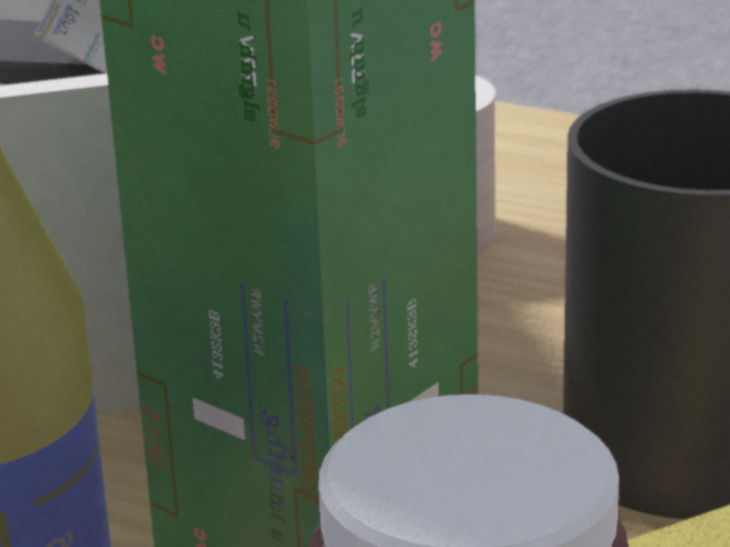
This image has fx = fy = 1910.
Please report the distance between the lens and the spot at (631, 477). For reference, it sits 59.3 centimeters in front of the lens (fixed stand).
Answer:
59.3 centimeters
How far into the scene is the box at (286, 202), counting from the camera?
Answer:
46.8 centimeters
